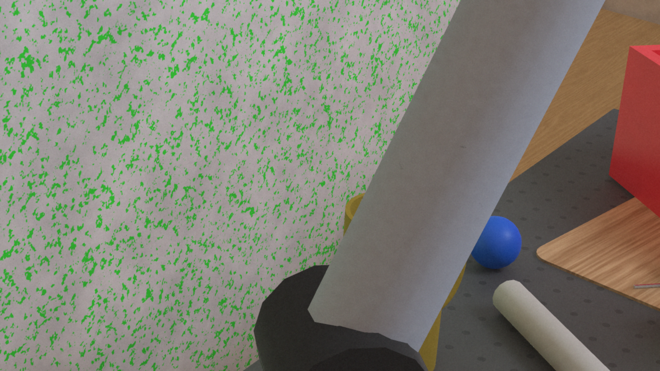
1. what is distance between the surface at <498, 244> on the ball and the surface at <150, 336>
~30.3 cm
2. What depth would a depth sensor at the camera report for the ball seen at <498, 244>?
Roughly 99.7 cm from the viewpoint.
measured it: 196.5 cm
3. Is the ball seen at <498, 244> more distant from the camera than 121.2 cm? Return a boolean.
True
